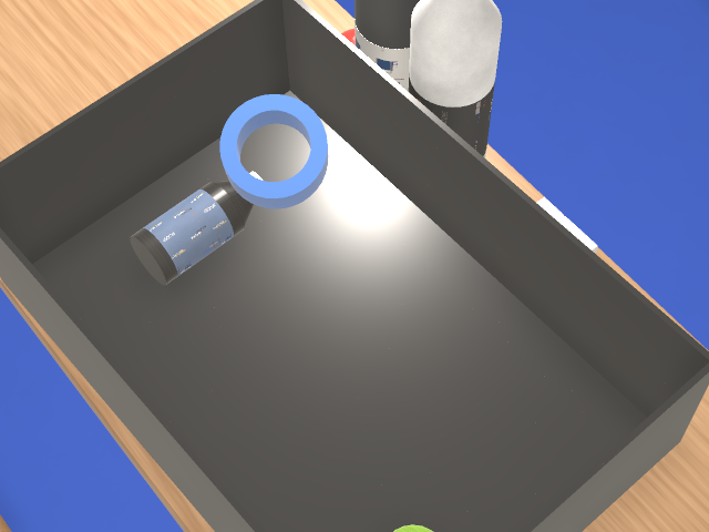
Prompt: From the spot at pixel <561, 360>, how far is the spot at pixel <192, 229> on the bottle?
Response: 0.4 m.

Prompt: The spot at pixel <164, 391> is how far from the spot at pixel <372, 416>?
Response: 0.21 m.

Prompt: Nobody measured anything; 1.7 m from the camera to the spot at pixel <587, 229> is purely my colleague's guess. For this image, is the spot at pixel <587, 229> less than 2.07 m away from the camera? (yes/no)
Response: No.

